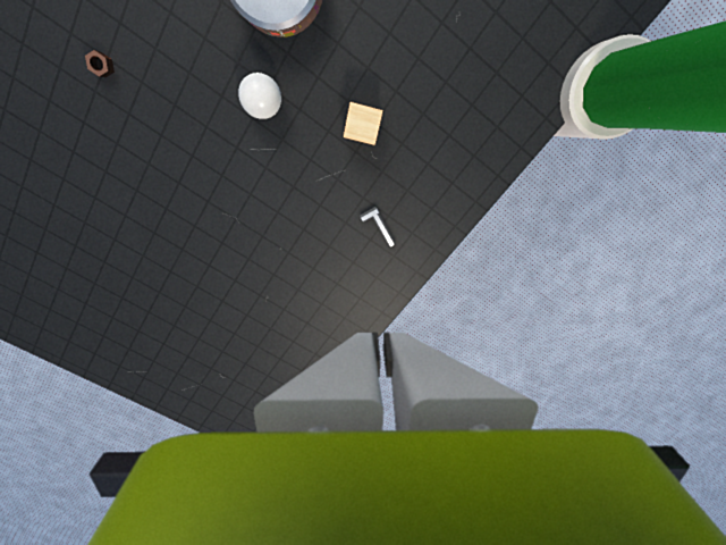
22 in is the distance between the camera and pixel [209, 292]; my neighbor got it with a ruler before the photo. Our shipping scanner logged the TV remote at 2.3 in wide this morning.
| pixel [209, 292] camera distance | 22 in |
